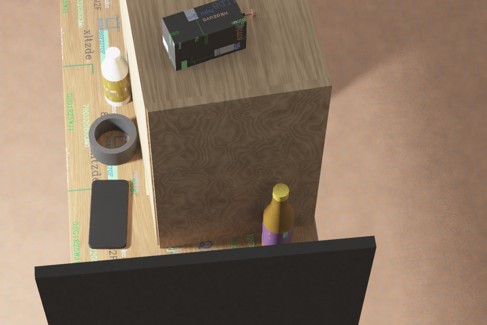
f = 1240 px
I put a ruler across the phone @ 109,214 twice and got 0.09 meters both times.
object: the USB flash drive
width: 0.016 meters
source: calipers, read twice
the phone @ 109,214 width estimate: 0.09 meters
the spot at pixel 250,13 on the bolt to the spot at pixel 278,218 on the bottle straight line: 0.48 meters
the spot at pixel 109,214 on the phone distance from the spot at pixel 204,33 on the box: 0.7 meters
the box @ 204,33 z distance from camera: 2.42 meters
